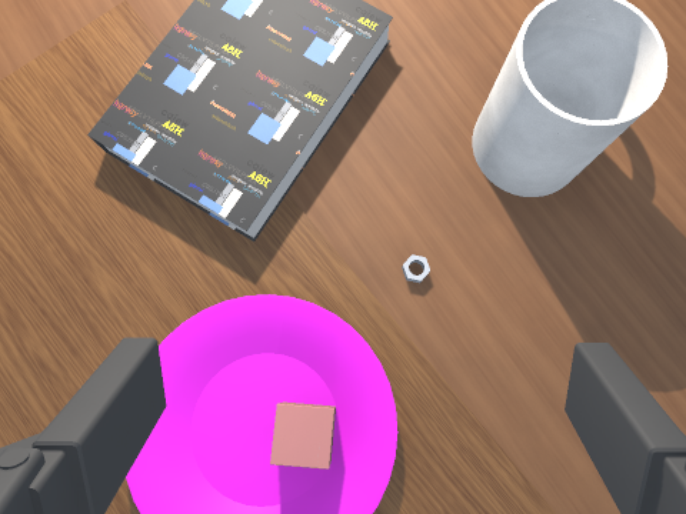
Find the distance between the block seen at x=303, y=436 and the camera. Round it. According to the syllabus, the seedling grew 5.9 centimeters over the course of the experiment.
The camera is 31 centimeters from the block seen at x=303, y=436.

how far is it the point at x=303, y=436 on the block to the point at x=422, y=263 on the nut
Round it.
I get 13 centimeters.

